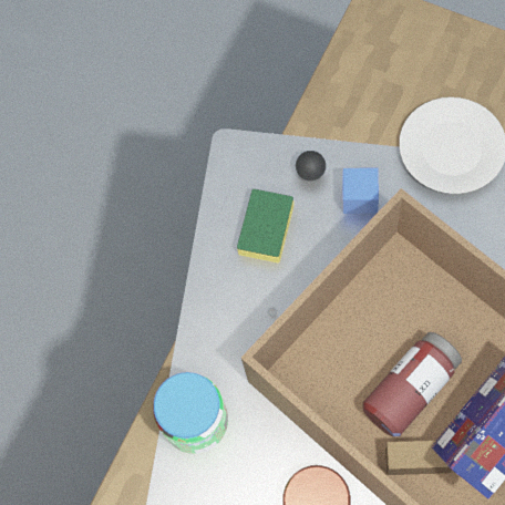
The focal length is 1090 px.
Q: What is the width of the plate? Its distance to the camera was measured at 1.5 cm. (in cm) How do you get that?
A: 1.5 cm can't be right, so I'll go by the picture.
Depth ≈ 153.3 cm
Edge pixels: (416, 109), (489, 181)
Size in the image = √((489 − 416)² + (181 − 109)²) = 103 px
True size = depth × size in the image / focal length = 153.3 × 103 / 1090 = 14.5 cm
